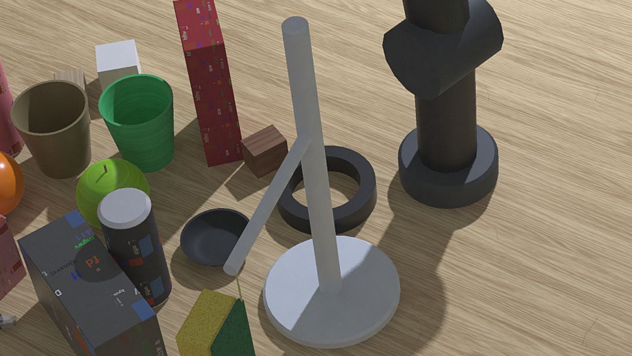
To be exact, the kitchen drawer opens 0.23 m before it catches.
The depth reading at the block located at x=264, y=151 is 1.7 m.
